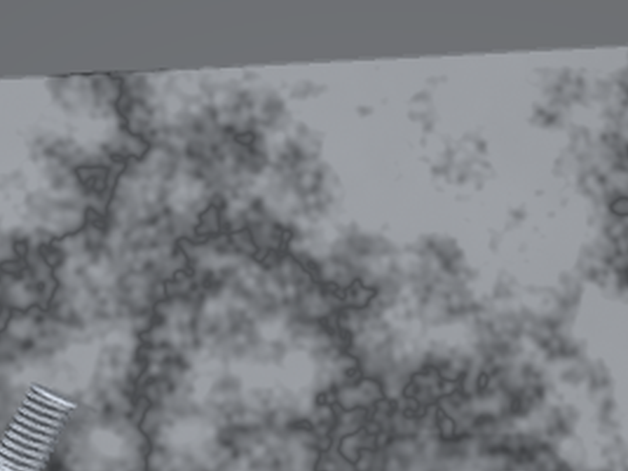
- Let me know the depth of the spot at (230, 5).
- Maybe 45 inches.
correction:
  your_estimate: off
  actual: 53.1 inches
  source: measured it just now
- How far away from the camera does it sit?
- 53.1 inches.
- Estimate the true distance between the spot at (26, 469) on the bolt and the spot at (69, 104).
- 5.6 inches
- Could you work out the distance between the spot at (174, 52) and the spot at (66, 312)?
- It comes to 43.7 inches.
